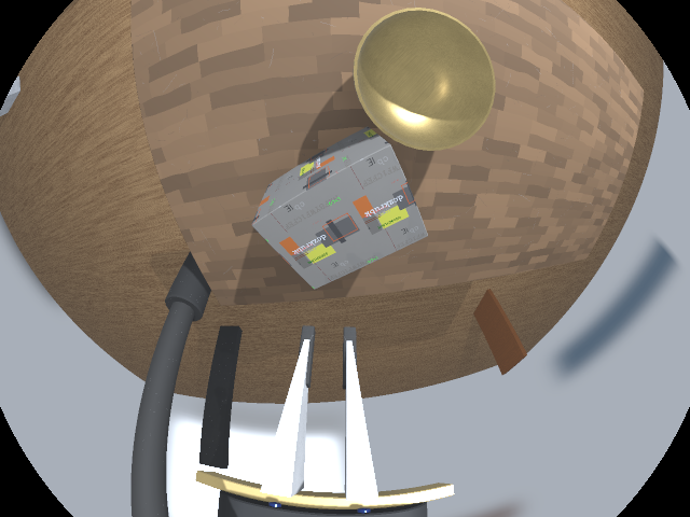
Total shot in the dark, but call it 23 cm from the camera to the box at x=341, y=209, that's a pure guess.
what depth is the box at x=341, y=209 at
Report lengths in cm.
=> 20.6 cm
